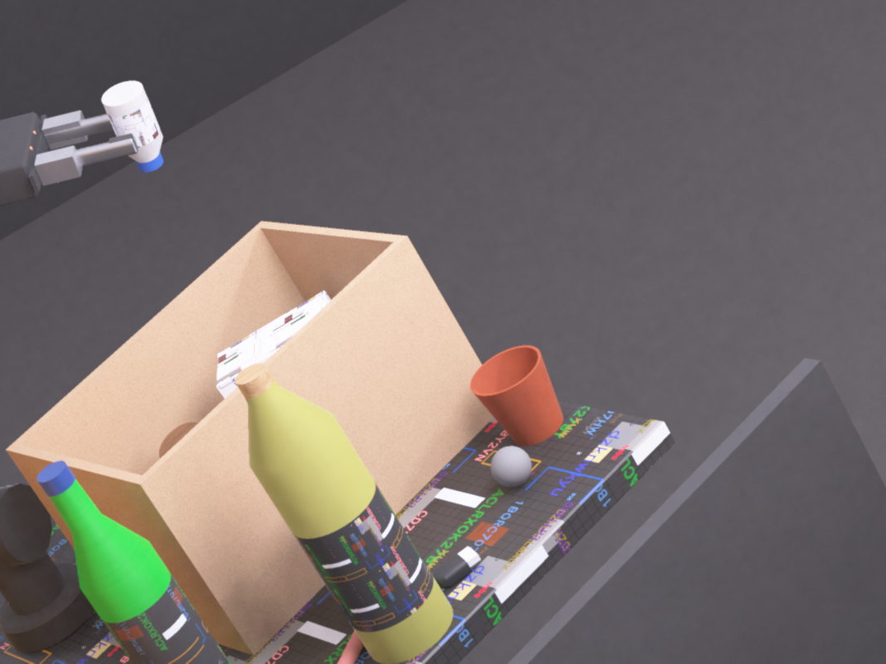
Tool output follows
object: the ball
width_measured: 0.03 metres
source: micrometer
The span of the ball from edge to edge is 0.03 metres.
